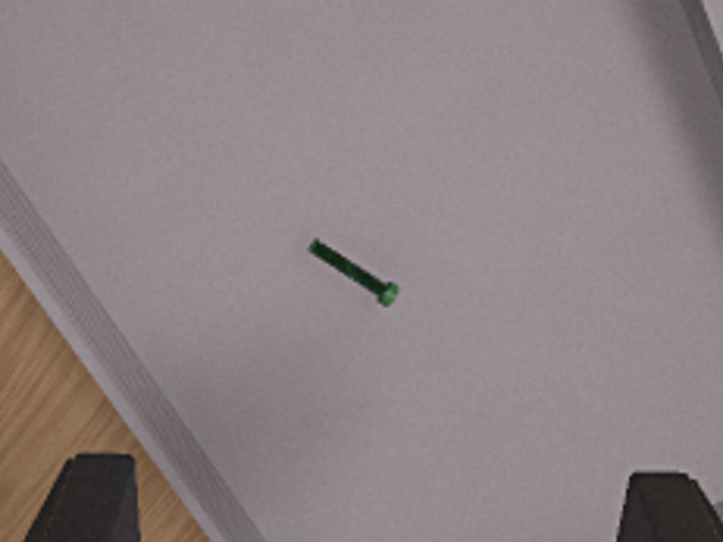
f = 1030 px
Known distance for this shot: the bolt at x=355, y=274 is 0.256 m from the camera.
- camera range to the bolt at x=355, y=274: 0.256 m
